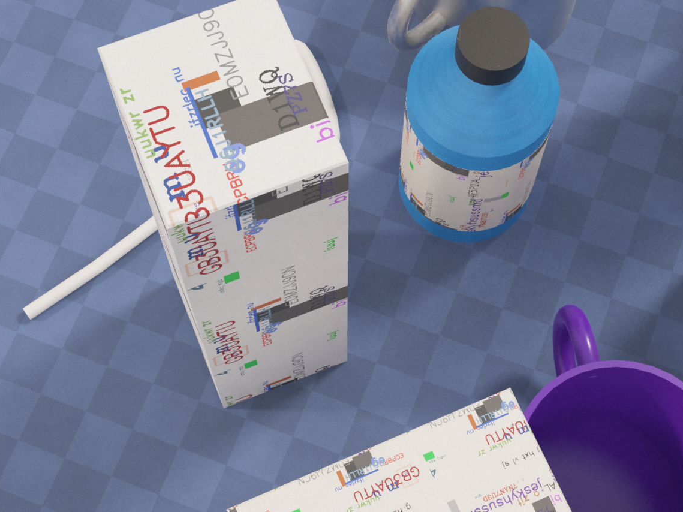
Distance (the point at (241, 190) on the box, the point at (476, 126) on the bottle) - 17 centimeters
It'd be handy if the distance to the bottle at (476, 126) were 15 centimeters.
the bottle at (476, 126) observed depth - 58 centimeters
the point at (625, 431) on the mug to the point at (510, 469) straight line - 19 centimeters
